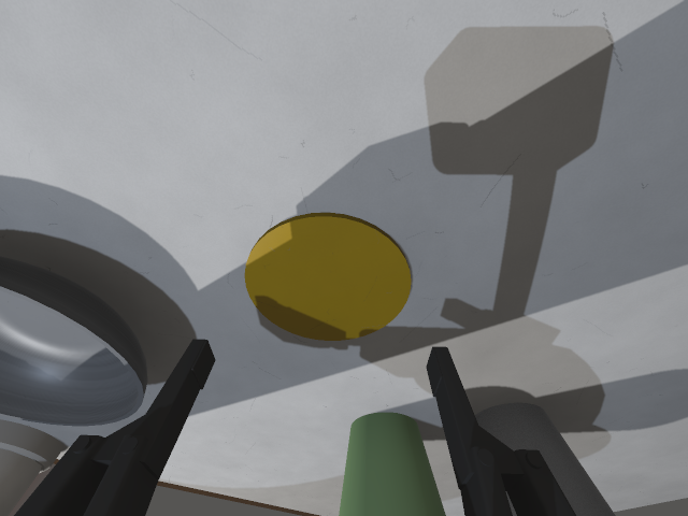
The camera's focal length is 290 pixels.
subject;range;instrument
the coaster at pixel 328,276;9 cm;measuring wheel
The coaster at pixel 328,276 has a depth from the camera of 9 cm.
